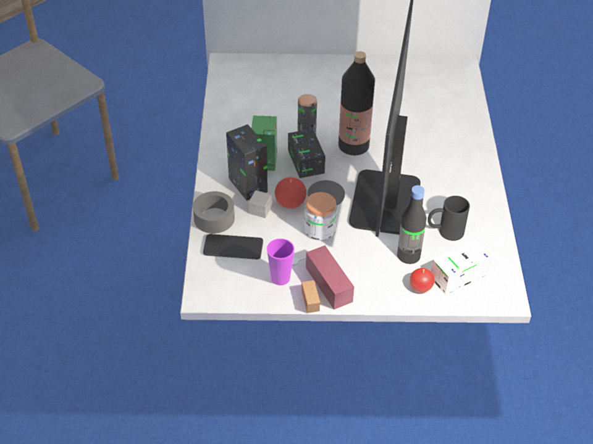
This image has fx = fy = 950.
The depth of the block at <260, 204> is 8 feet.
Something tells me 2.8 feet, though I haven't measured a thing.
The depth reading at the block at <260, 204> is 8 feet.
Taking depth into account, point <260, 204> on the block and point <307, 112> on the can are 1.1 feet apart.
